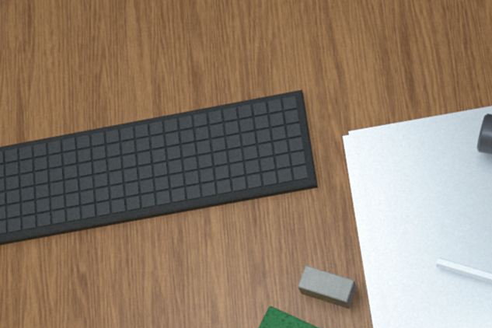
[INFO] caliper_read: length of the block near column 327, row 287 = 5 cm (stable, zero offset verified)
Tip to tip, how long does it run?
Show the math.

Real size ≈ 5.0 cm (given)
So the length is 5.0 cm.
